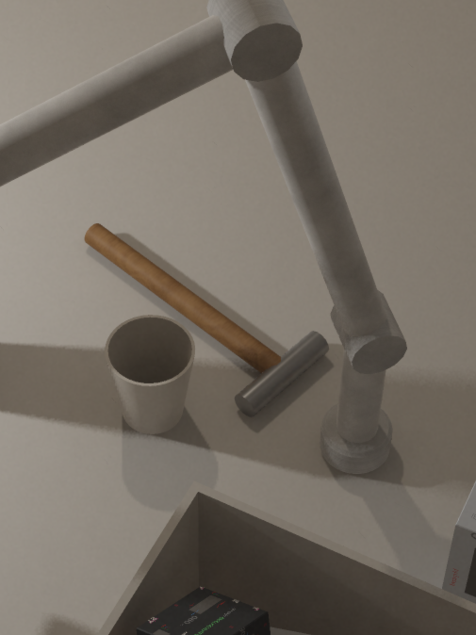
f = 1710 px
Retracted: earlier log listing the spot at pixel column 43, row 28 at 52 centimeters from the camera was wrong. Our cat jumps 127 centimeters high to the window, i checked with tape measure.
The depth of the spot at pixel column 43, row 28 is 202 centimeters.
